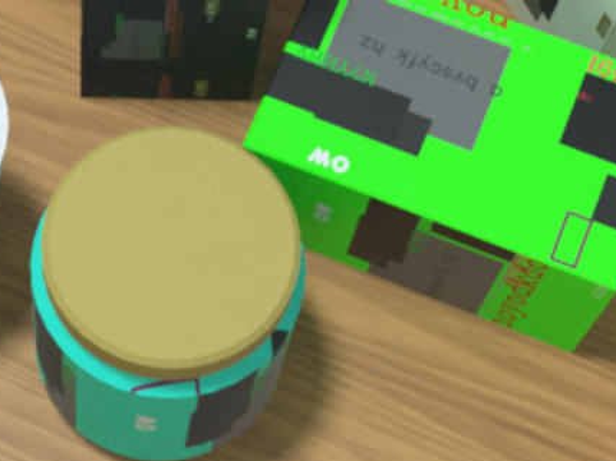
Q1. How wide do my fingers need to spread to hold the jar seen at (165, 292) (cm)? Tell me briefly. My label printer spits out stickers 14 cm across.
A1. I'd put it at 8.1 cm.

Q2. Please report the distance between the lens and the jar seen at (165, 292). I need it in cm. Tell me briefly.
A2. Maybe 58.3 cm.

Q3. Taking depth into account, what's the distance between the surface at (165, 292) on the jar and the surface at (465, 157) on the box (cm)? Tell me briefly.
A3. 11.9 cm

